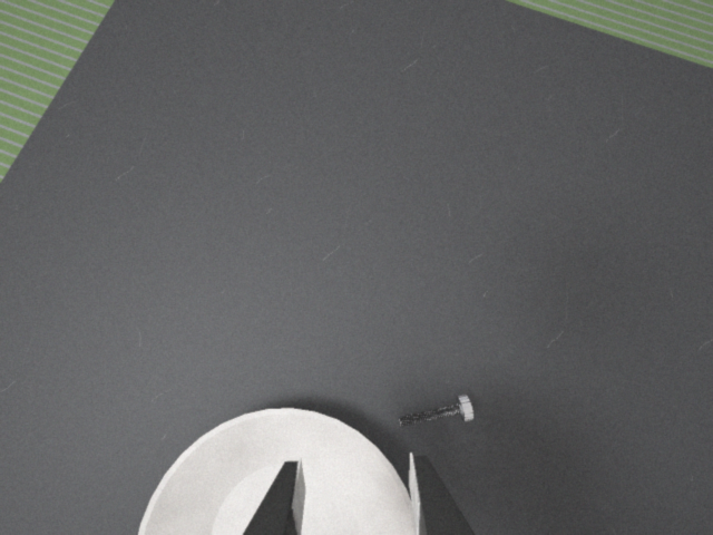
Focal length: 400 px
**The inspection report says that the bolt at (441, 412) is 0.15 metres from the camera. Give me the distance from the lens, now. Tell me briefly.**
In camera coordinates, the bolt at (441, 412) has a depth of 0.15 metres.

